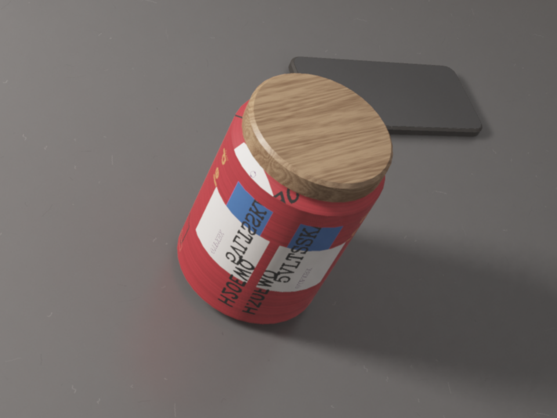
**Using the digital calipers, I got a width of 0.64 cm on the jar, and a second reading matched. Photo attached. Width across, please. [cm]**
About 8.7 cm, going by the photo. Is 0.64 cm a typo?

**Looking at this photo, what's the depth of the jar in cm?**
57.7 cm

